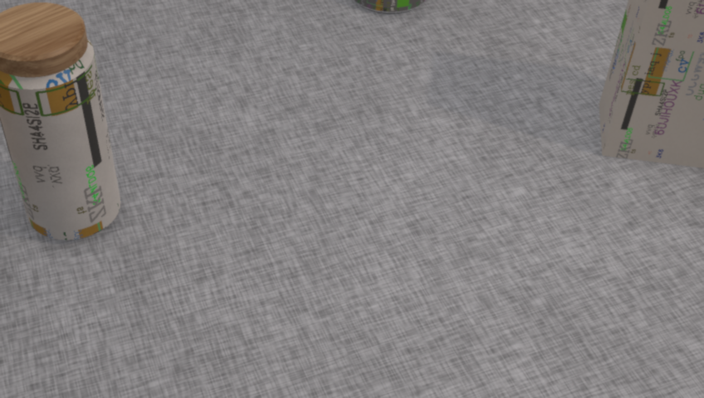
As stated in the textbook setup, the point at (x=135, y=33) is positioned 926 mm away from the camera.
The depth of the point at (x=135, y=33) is 926 mm.
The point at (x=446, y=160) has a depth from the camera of 816 mm.
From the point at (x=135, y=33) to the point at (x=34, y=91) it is 312 mm.
